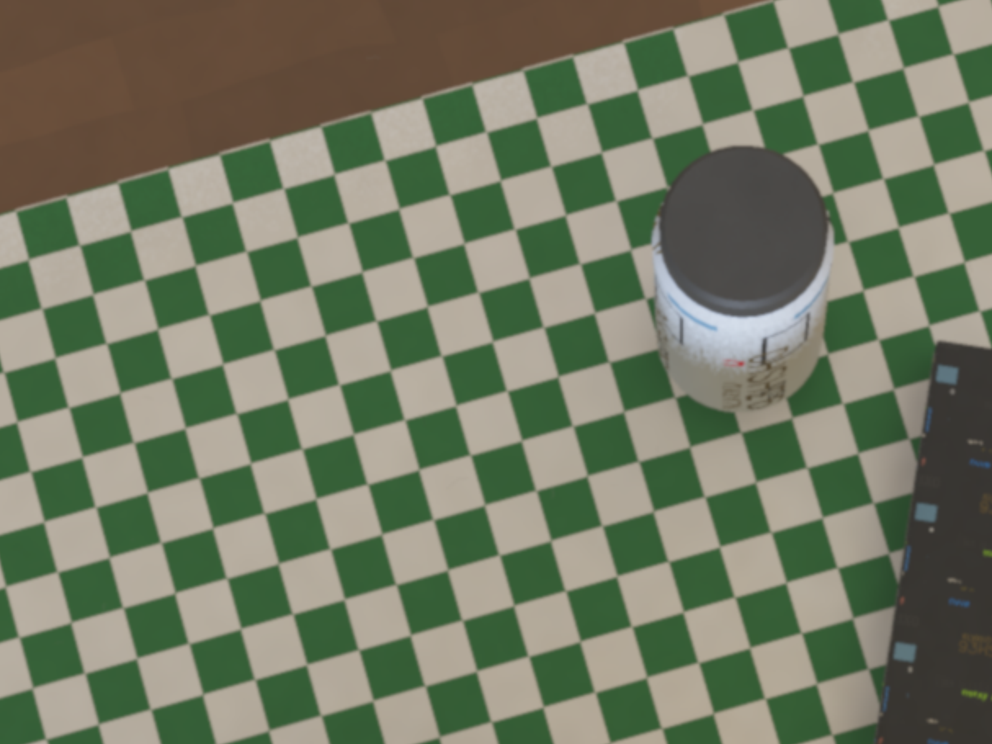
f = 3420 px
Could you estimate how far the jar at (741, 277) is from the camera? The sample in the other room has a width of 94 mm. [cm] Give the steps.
Real size ≈ 6.1 cm
Edge pixels: (654, 278), (829, 278)
Apparent size = 829 − 654 = 175 px
Distance from the camera = focal length × real size ÷ apparent size = 3420 × 6.1 ÷ 175 = 119.2 cm
